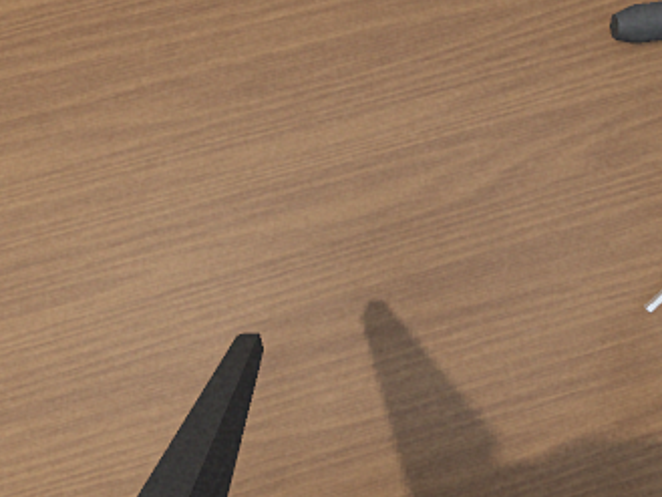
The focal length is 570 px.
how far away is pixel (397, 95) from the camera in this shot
about 7.9 inches
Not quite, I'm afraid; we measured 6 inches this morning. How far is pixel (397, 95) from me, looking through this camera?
6 inches
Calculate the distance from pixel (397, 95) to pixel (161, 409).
about 4 inches
